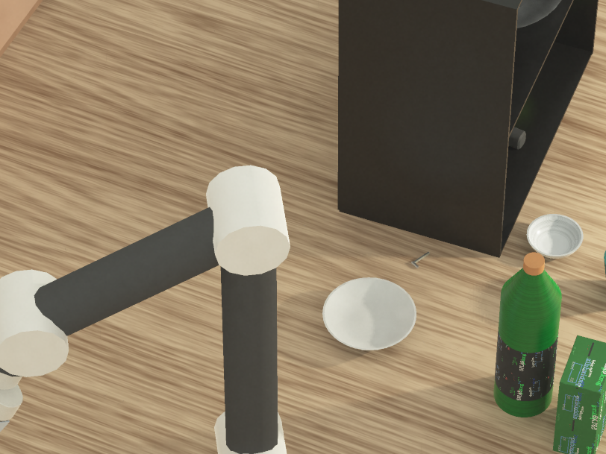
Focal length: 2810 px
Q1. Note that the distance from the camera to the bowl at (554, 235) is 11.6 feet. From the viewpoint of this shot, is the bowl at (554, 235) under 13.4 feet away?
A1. yes

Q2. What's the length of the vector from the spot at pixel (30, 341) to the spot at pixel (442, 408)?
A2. 2 feet

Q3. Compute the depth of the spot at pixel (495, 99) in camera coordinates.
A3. 10.9 feet

